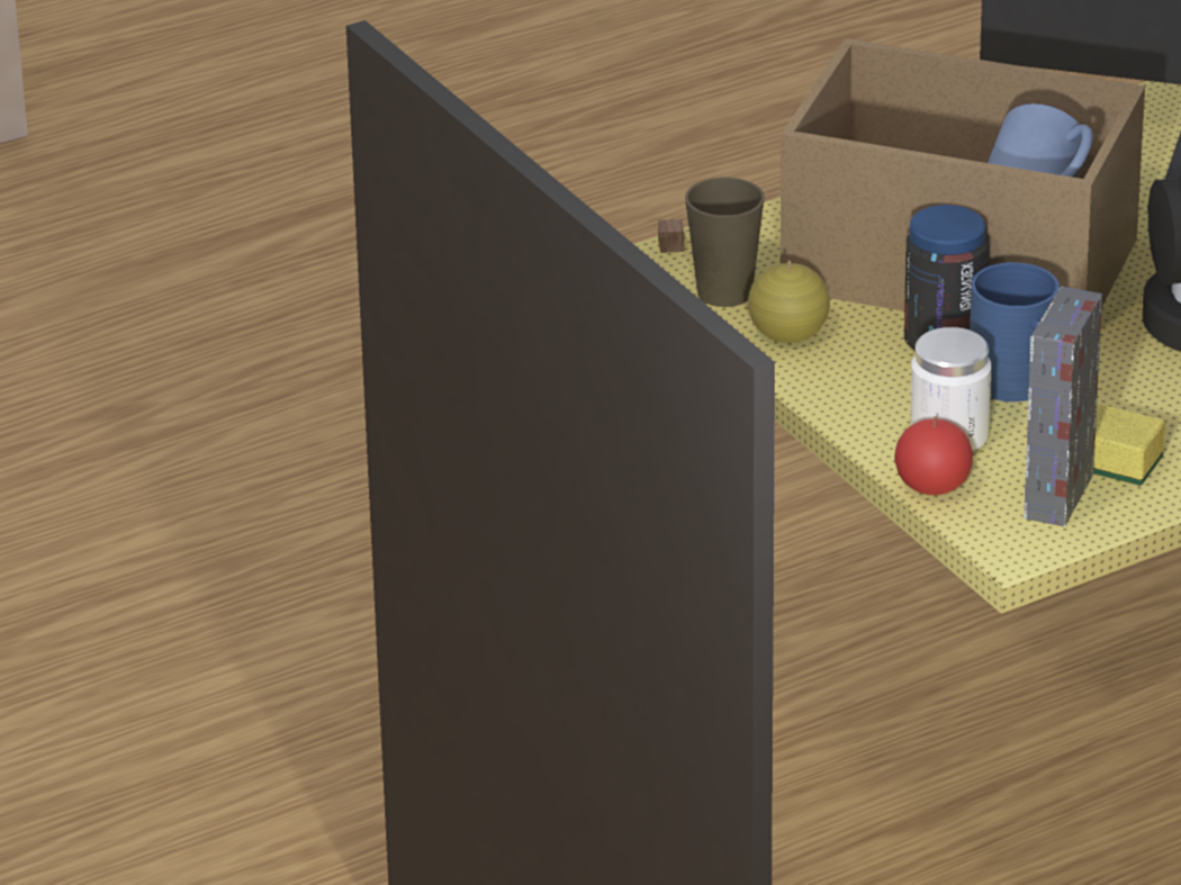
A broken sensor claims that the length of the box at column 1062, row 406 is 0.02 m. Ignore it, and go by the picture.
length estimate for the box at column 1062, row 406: 0.21 m
